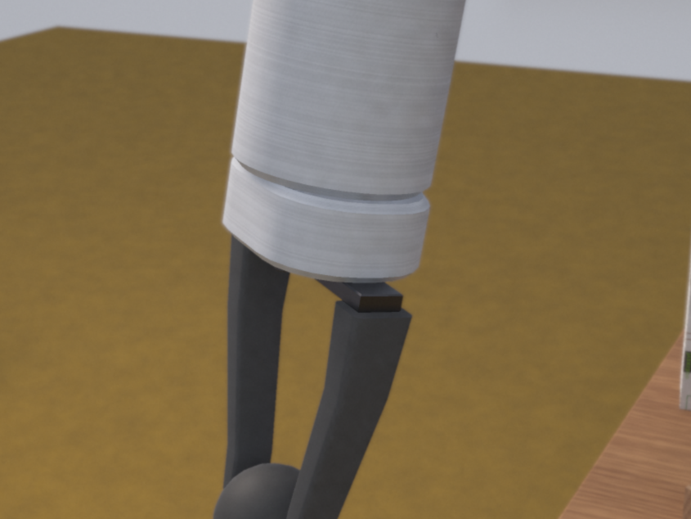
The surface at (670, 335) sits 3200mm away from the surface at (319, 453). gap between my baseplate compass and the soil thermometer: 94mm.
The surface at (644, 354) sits 3467mm from the camera.
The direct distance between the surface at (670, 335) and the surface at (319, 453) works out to 3200mm.
